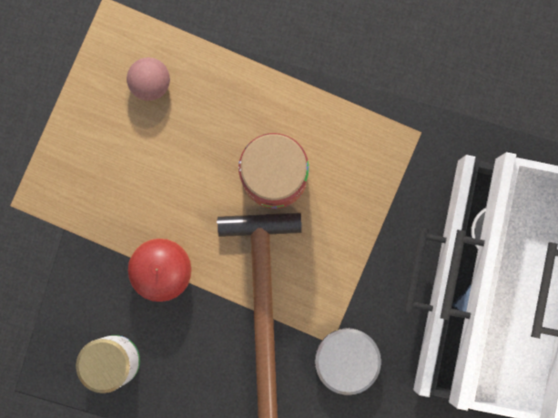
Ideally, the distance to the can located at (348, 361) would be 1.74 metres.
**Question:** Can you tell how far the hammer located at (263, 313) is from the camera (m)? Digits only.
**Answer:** 1.77

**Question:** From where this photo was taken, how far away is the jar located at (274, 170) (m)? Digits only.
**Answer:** 1.67

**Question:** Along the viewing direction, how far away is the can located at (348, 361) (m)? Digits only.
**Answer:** 1.76

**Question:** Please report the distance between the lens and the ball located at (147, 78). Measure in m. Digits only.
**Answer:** 1.76

